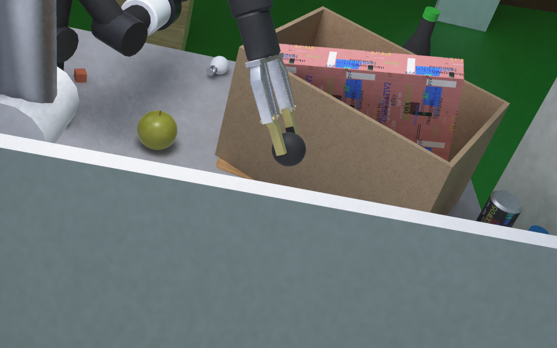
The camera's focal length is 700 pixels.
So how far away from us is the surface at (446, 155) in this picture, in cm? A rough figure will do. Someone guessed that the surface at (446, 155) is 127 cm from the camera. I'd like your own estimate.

115

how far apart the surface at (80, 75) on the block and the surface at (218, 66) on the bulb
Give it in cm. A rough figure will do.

27

